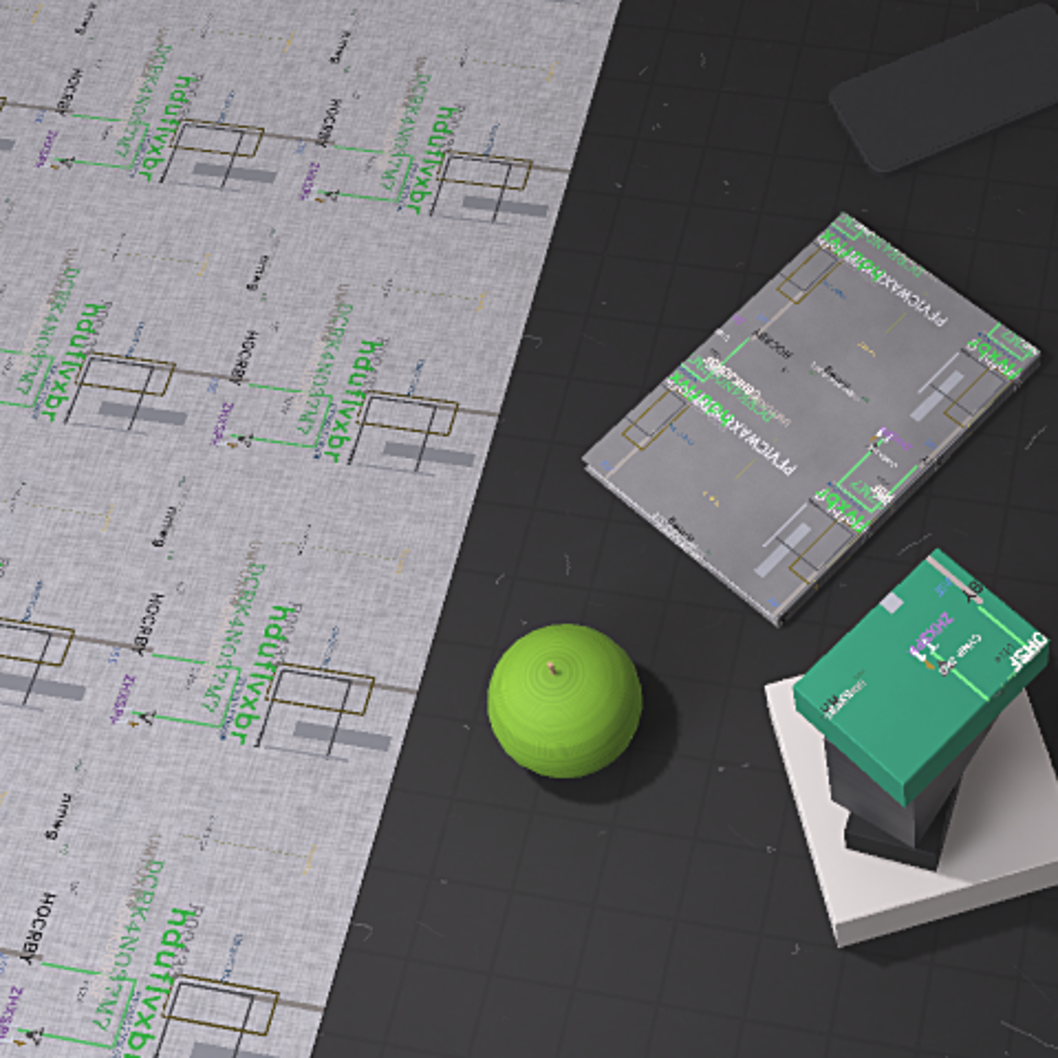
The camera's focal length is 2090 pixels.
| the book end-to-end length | 21.2 centimetres |
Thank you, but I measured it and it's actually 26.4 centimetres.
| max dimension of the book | 26.4 centimetres |
